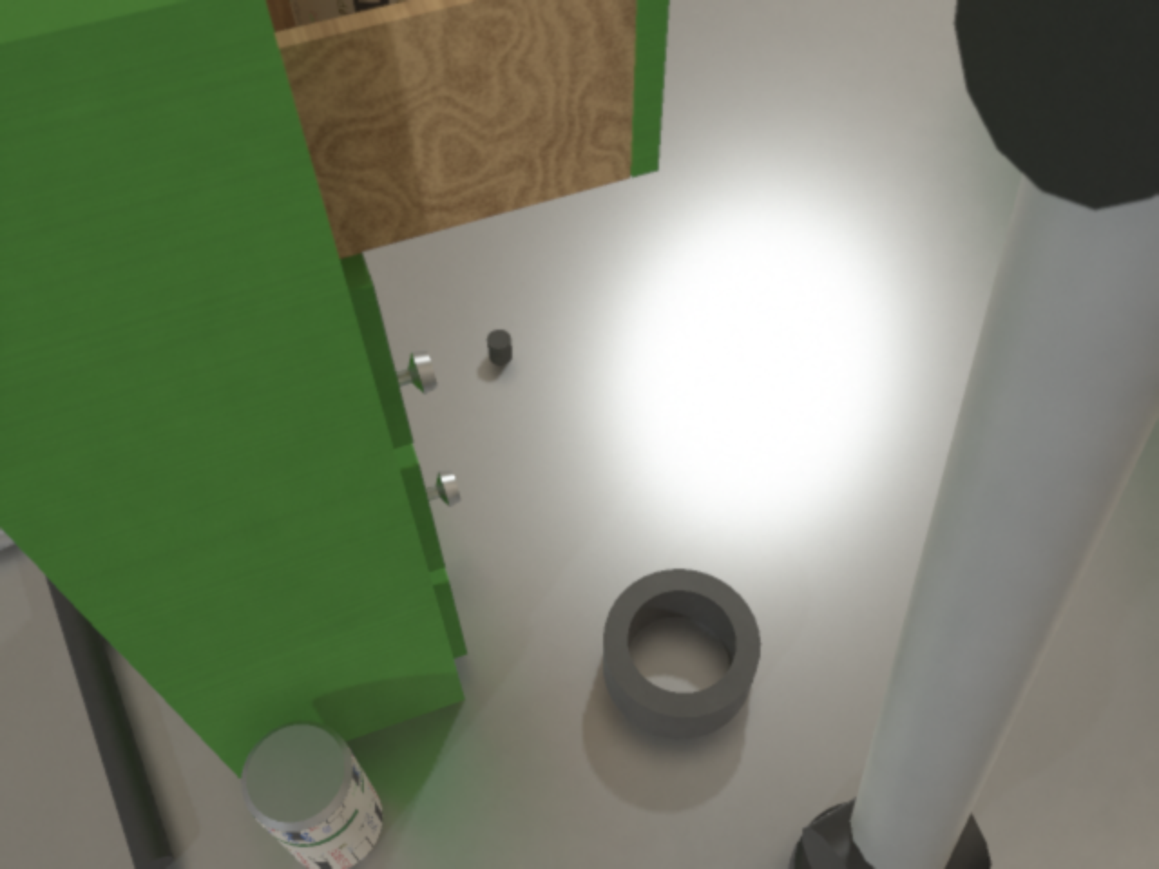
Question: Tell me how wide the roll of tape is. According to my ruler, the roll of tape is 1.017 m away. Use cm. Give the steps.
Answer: Depth = 101.7 cm (given)
Endpoints: (603, 653), (759, 653)
Size in pixels = 759 − 603 = 156 px
Focal length ≈ 1140 px
Physical size = depth × size in pixels ÷ focal length = 101.7 × 156 ÷ 1140 = 13.9 cm
